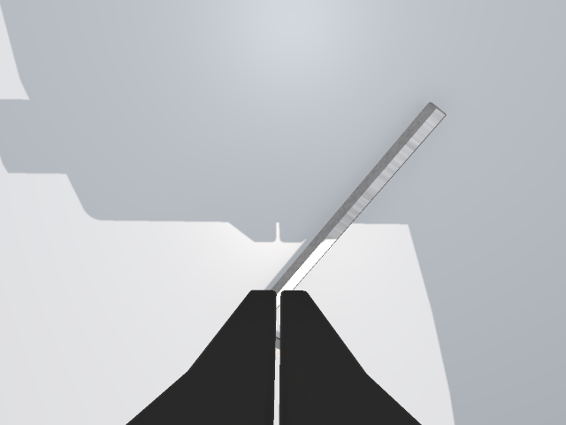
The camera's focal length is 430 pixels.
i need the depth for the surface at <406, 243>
~120 millimetres
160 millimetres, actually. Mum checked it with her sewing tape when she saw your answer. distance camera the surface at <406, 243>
160 millimetres
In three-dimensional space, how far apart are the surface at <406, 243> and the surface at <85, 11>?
~128 millimetres
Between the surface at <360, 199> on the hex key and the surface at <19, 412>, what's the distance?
~190 millimetres
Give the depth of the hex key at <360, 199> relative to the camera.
~144 millimetres
